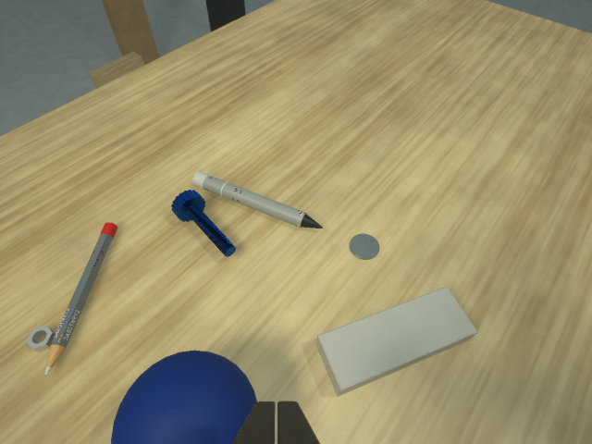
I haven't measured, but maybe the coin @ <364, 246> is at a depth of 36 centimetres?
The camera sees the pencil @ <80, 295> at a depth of 23.6 centimetres.
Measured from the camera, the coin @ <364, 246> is 27.1 centimetres away.
